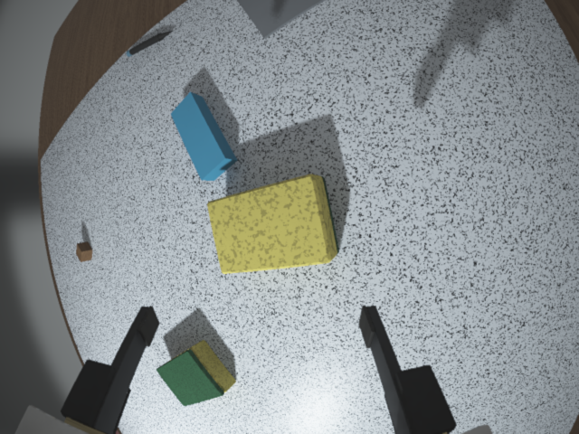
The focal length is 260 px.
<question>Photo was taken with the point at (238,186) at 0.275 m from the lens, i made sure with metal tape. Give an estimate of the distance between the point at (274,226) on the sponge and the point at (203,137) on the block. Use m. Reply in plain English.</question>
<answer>Straight line: 0.127 m.</answer>
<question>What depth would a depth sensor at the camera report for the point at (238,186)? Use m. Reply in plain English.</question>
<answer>0.275 m.</answer>
